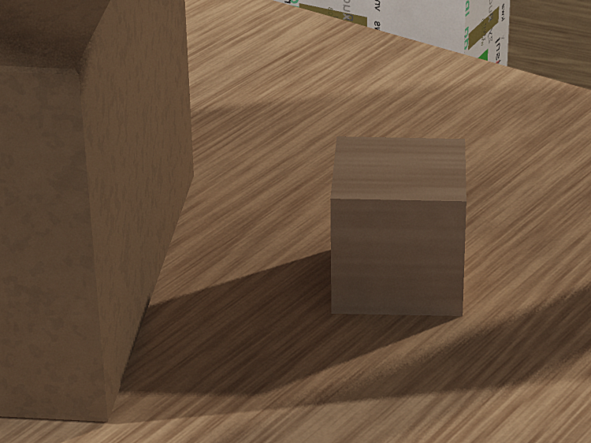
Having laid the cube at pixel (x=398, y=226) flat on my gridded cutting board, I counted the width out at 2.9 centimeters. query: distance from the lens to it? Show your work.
Actual size ≈ 2.9 cm (from the question)
Edges: (331, 224), (465, 227)
Apparent size = √((465 - 331)² + (227 - 224)²) = 134 px
Focal length ≈ 1930 px
Depth = focal length × actual size / apparent size = 1930 × 2.9 / 134 = 41.8 cm
